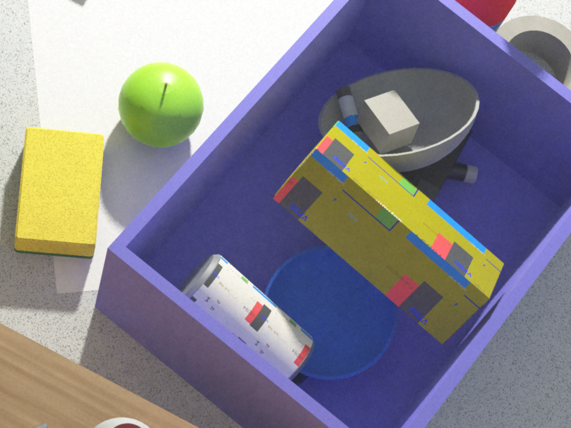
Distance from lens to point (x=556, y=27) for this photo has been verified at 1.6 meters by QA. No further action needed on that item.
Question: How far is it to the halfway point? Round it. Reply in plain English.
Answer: It works out to 0.8 meters.

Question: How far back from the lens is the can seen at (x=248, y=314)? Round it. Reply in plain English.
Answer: That's 1.3 meters.

